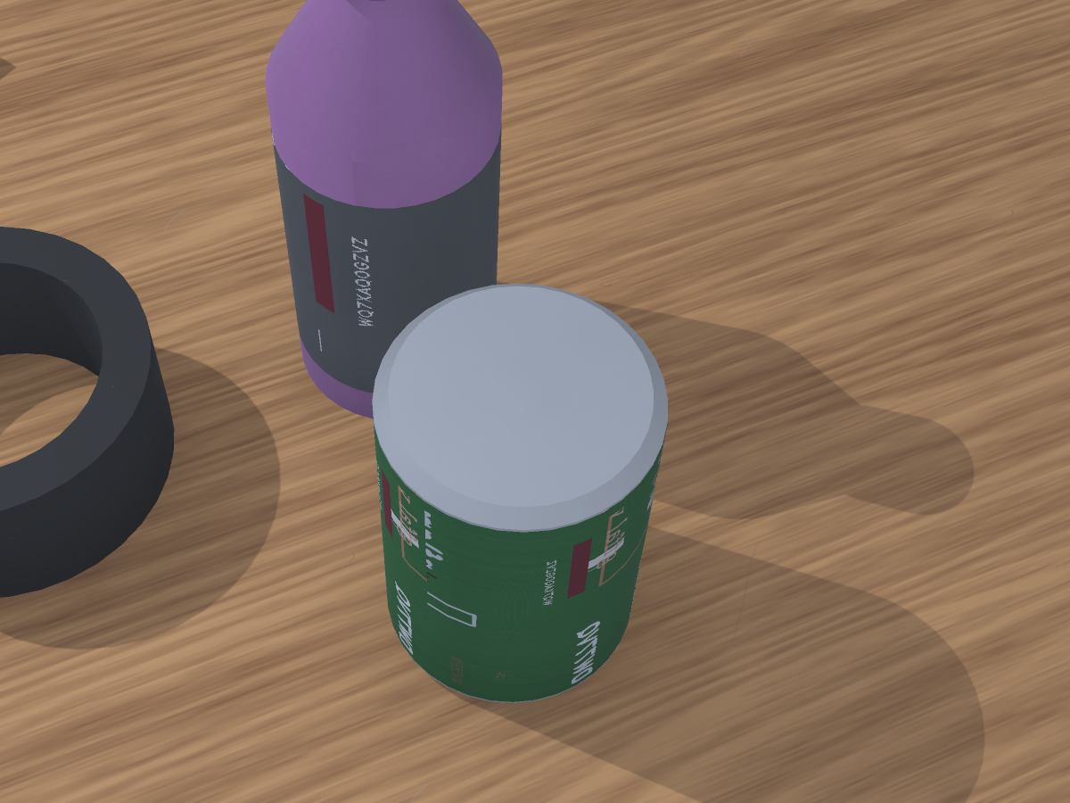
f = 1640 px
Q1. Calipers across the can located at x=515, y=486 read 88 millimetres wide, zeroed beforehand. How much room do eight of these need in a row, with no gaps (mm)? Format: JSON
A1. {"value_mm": 704}

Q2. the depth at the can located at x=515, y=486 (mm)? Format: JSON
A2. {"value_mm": 484}

